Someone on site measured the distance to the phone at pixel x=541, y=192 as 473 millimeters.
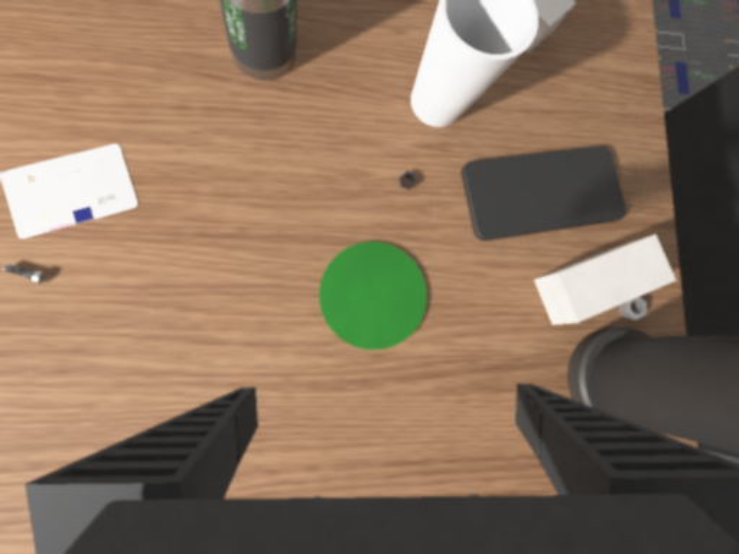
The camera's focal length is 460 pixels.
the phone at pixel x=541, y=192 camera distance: 473 millimeters.
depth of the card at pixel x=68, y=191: 405 millimeters.
